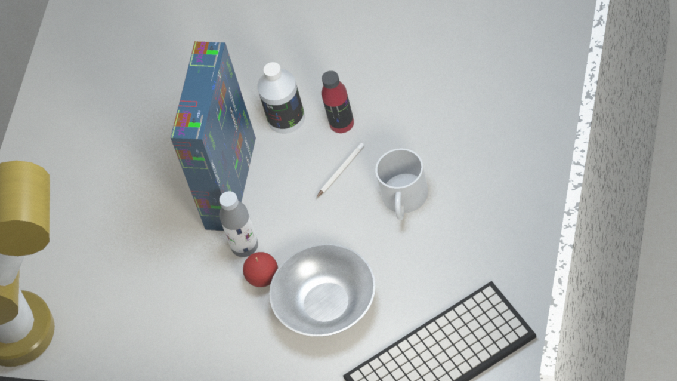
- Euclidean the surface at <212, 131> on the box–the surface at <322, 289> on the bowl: 0.34 metres
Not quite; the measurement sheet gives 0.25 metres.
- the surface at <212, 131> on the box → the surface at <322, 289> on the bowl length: 0.25 metres
